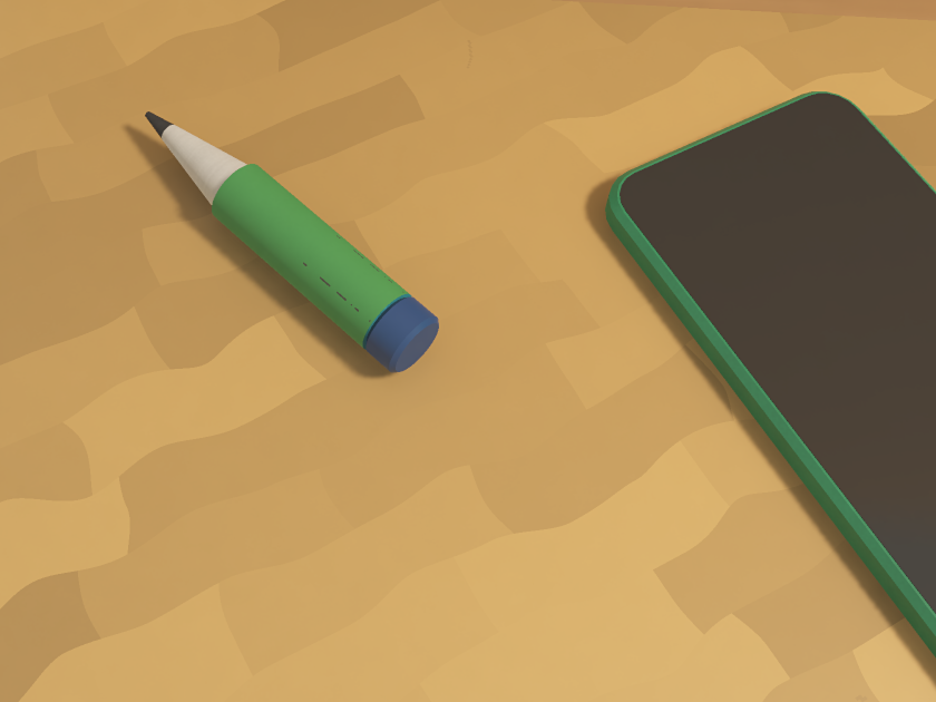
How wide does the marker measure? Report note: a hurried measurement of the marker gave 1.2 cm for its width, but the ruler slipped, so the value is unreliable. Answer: 1.4 cm
